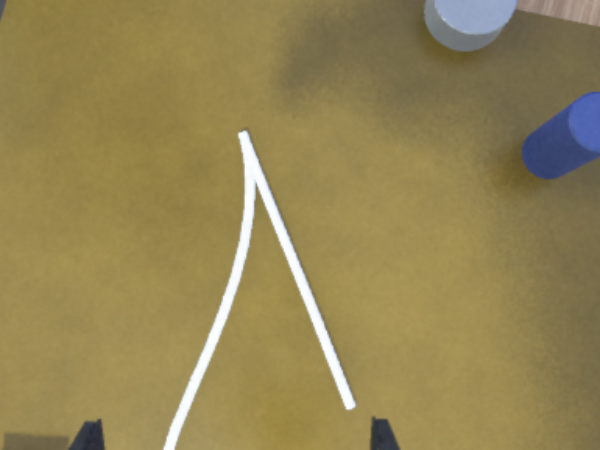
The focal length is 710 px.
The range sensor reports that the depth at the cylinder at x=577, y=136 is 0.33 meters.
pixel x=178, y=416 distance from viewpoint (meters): 0.38
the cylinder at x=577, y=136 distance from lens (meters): 0.33
